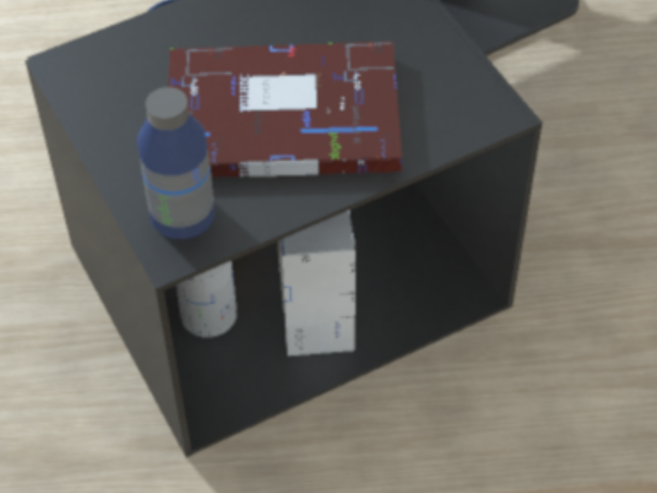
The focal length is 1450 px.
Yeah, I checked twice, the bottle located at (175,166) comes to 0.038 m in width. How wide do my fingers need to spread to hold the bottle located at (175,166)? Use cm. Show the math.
Actual size = 3.8 cm (as stated)
Answer: 3.8 cm
